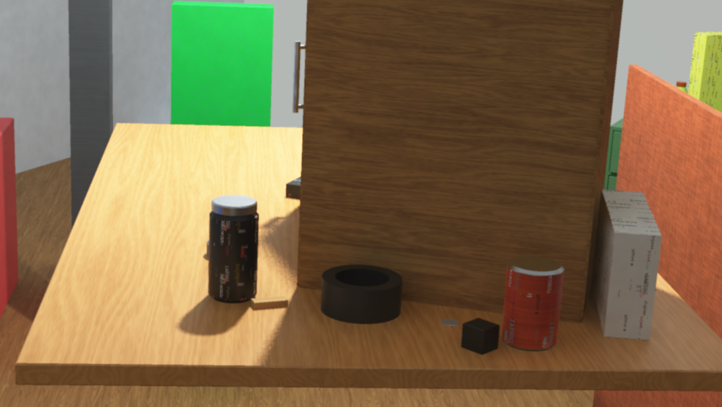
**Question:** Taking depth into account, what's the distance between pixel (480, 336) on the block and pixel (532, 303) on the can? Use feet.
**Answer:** Approximately 0.3 ft

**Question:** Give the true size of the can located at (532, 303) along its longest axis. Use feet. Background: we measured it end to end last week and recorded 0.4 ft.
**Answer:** 0.4 ft

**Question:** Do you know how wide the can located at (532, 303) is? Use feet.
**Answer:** Approximately 0.2 ft

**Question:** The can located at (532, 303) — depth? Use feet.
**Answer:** Approximately 5.4 ft

